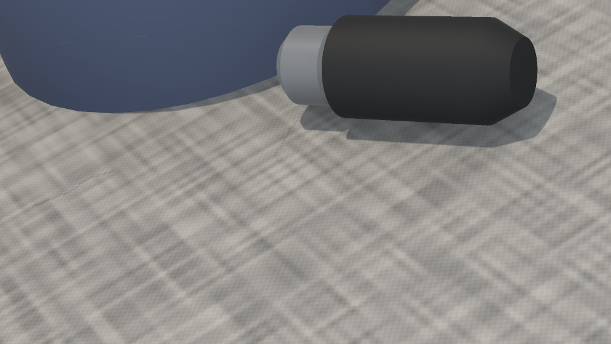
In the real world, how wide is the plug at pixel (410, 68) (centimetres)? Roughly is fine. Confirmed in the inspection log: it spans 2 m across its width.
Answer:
2 m can't be right. It looks like about 2 centimetres.
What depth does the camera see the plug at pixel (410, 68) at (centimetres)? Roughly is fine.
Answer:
30 centimetres
